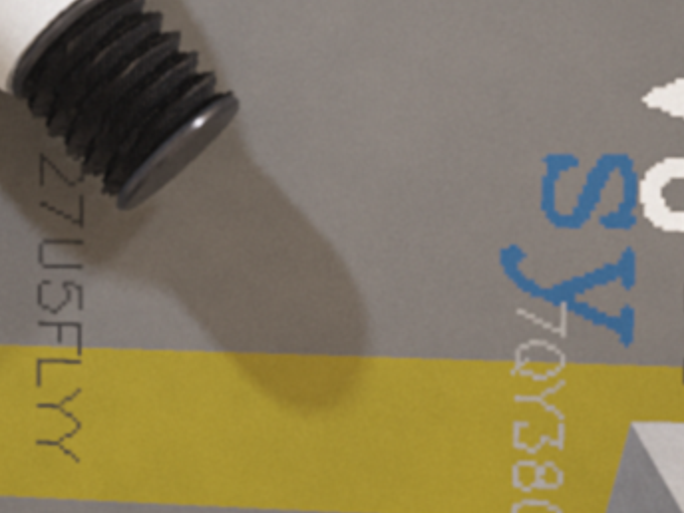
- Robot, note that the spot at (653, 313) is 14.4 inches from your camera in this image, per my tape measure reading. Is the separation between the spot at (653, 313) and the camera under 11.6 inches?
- no
